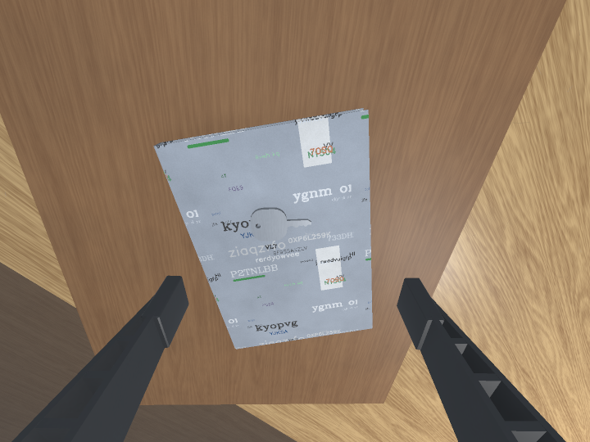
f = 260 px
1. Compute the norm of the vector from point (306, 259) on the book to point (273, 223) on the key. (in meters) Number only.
0.046
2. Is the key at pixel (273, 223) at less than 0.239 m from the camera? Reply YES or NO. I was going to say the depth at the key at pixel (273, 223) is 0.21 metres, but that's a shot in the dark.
YES.
